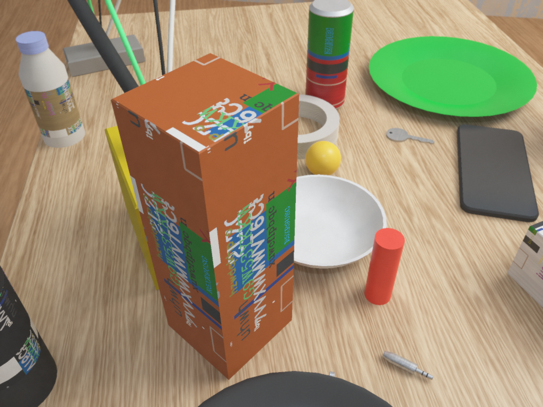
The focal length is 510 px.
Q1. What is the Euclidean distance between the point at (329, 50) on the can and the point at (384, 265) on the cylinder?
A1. 31 cm

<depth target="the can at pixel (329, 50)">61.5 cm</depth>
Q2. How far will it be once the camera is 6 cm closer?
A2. 55.5 cm

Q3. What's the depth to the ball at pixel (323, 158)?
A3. 55.2 cm

